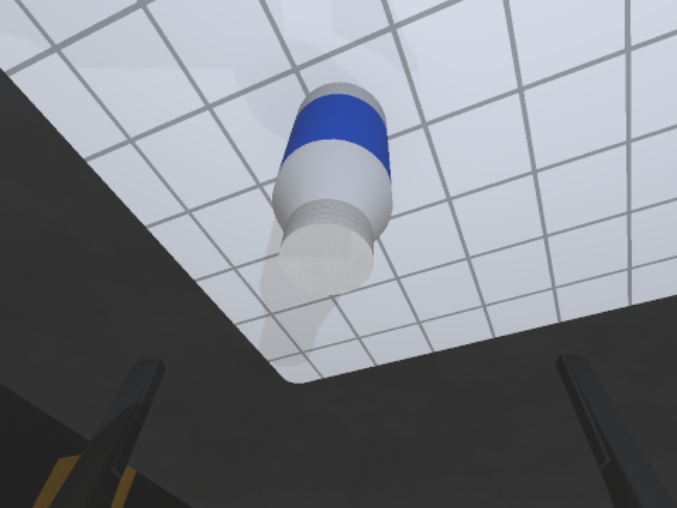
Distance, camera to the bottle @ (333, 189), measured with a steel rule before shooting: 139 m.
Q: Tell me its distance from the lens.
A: About 139 millimetres, going by the photo. Is 139 m a typo?
